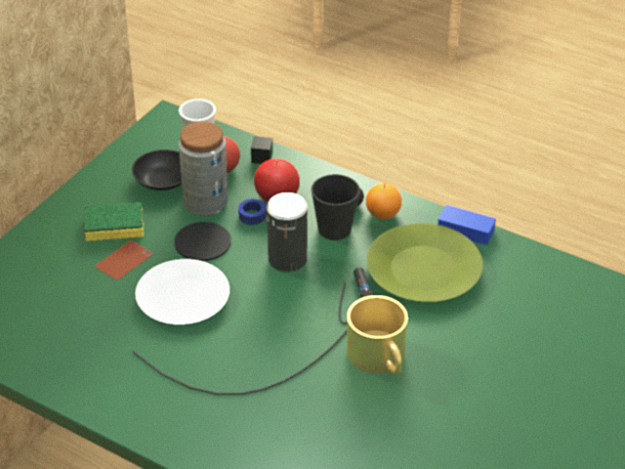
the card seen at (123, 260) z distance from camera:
7.6 ft
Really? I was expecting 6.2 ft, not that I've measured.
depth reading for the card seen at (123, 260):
7.6 ft
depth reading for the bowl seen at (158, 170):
8.2 ft
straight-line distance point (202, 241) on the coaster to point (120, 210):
0.5 ft
